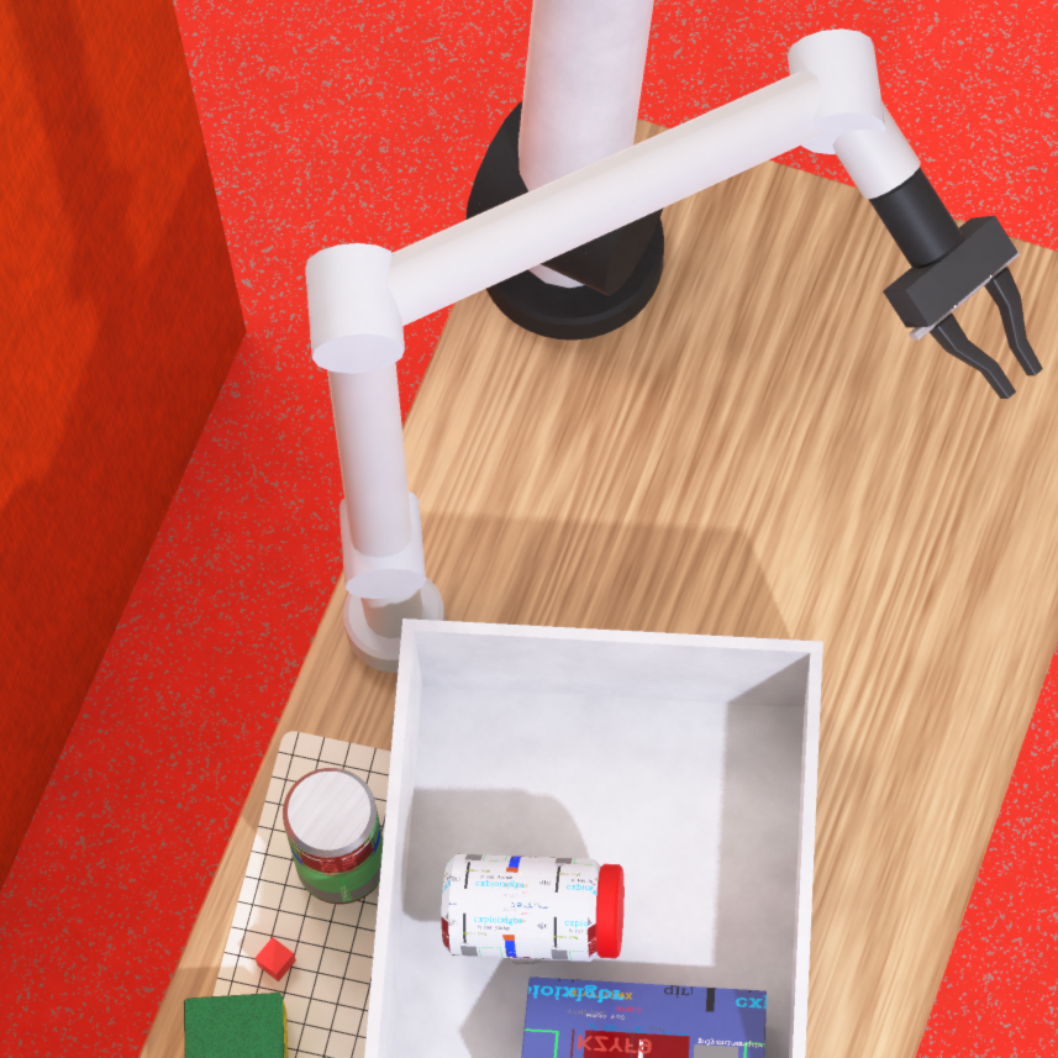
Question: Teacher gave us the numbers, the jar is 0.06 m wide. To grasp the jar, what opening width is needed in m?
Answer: 0.06 m

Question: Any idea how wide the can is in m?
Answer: ~0.05 m

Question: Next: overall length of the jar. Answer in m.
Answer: ~0.11 m

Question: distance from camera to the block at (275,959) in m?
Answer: ~2.36 m

